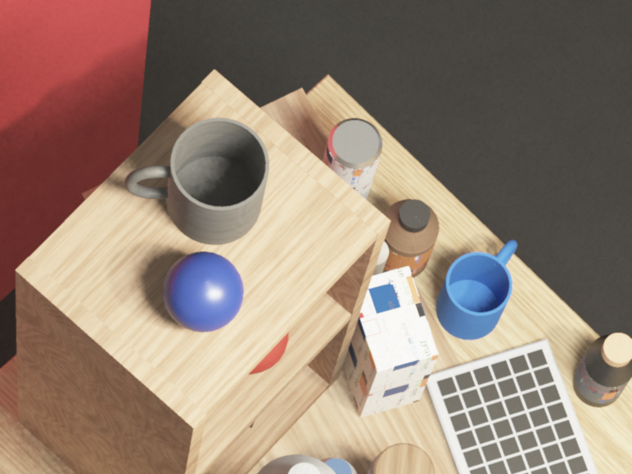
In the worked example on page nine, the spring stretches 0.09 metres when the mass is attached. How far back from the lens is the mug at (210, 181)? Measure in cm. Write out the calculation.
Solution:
Physical span ≈ 9.0 cm
Opposite edges: (174, 148), (259, 213)
Span in the image = √((259 - 174)² + (213 - 148)²) = 107 px
Focal length ≈ 3050 px
Distance from the camera = focal length × physical span / span in the image = 3050 × 9.0 / 107 = 256.5 cm
